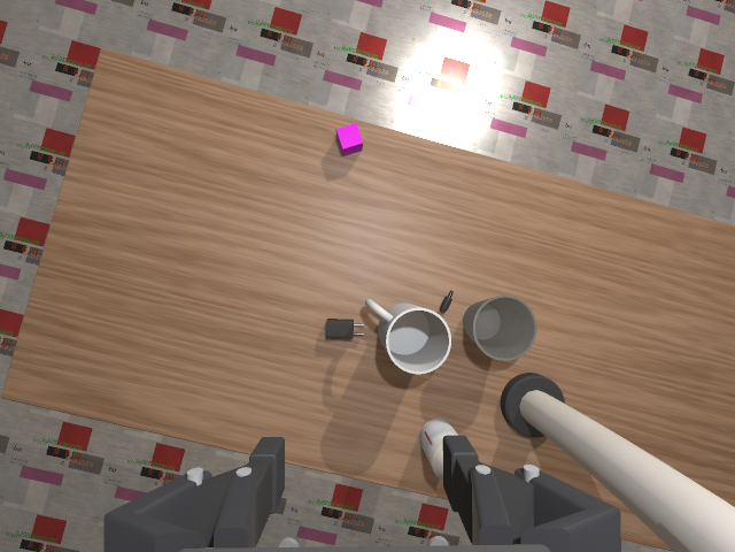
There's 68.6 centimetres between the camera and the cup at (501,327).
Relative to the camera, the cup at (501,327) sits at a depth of 68.6 centimetres.
